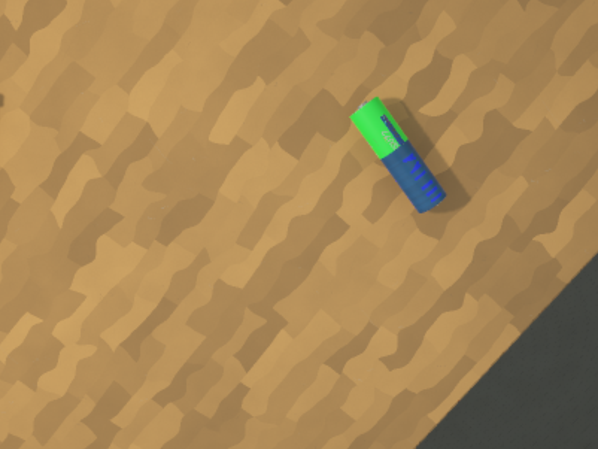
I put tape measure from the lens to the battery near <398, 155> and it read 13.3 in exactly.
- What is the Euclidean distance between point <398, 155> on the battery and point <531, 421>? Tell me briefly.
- 58.5 in
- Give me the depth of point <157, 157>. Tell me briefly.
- That's 14.5 in.
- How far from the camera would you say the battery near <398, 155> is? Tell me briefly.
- It's 13.3 in, as stated.
